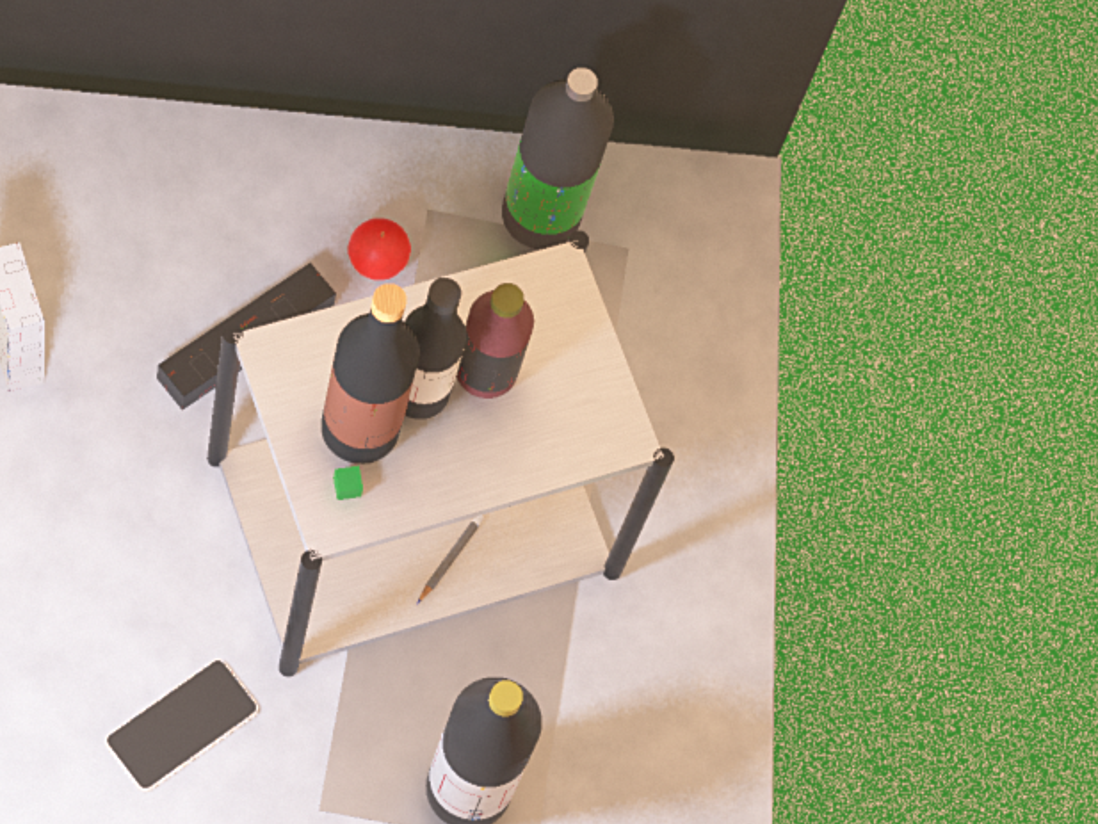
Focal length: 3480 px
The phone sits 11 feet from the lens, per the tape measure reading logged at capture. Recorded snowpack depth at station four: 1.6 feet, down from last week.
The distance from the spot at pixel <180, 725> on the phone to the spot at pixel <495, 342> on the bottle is 2 feet.
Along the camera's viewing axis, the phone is 11 feet out.
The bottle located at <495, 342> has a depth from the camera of 10 feet.
